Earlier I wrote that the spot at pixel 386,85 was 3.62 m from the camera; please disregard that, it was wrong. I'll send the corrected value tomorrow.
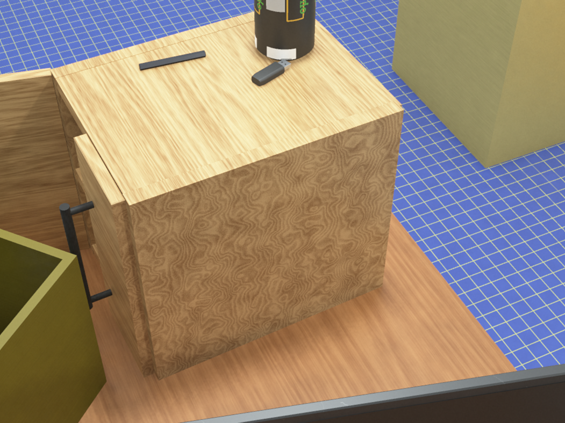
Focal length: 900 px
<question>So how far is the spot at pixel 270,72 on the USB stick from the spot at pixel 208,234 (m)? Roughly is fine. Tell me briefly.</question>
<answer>0.2 m or so.</answer>
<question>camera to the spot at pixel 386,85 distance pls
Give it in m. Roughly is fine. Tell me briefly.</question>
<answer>It's 2.9 m away.</answer>
